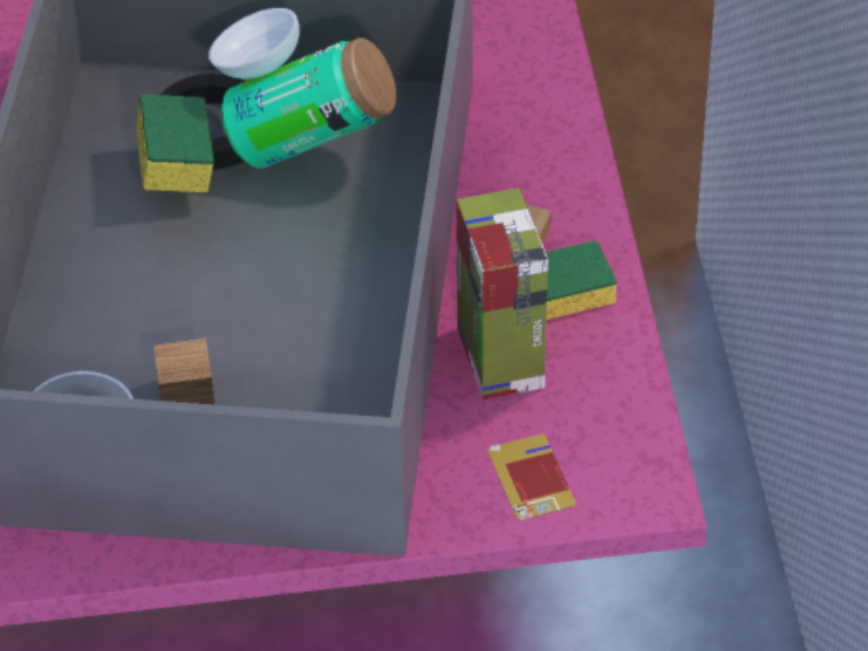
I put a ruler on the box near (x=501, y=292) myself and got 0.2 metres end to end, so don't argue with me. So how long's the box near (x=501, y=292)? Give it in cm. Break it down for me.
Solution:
True size = 20.0 cm (given)
There's nothing to calculate: the length is 20.0 cm.
